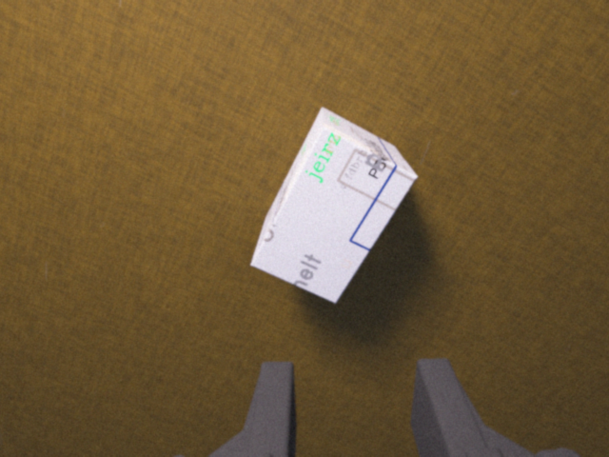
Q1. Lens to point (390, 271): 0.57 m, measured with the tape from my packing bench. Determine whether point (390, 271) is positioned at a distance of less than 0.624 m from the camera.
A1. yes

